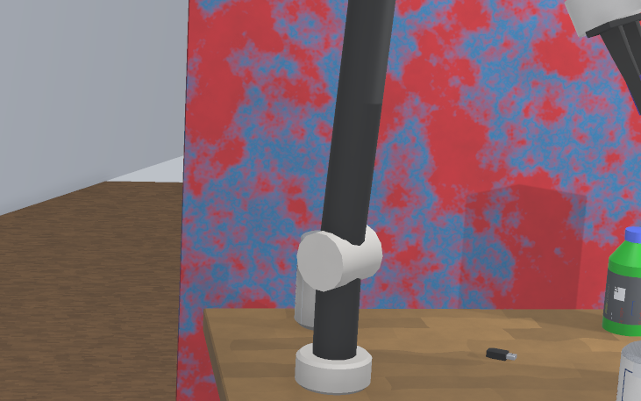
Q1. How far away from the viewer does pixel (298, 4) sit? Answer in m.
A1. 2.27 m

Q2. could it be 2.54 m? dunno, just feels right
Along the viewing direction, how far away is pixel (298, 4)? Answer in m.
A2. 2.27 m

